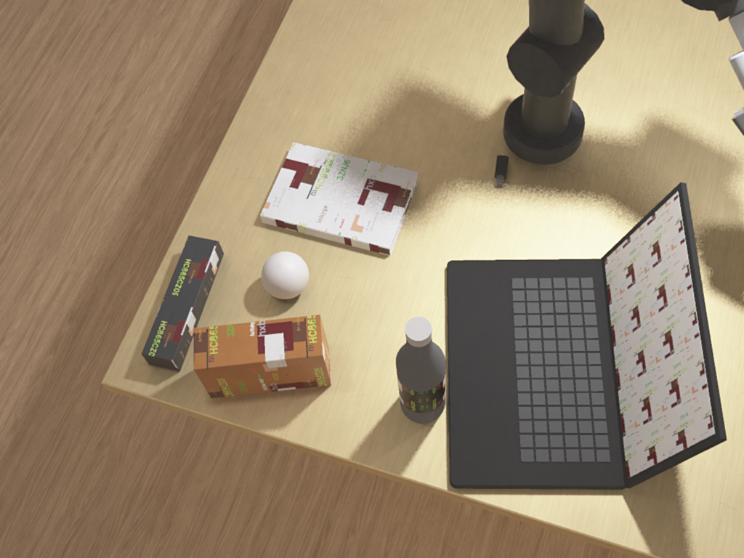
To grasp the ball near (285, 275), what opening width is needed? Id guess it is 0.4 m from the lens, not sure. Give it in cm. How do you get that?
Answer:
Depth: about 129.2 cm
Opposite edges: (268, 258), (301, 291)
Apparent size = sqrt((301 - 268)^2 + (291 - 258)^2) = 47 px
Focal length: about 940 px
Physical size = depth * apparent size / focal length = 129.2 * 47 / 940 = 6.5 cm
